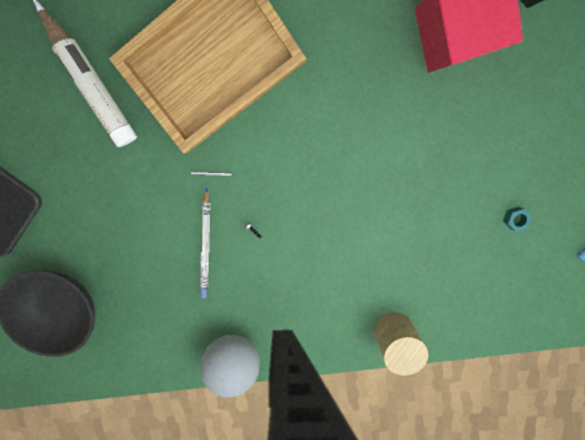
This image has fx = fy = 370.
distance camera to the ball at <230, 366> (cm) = 33.4
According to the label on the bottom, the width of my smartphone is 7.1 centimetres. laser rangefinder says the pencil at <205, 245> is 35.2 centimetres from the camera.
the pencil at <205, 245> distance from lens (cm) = 35.2
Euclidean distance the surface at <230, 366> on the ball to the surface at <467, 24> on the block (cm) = 33.1
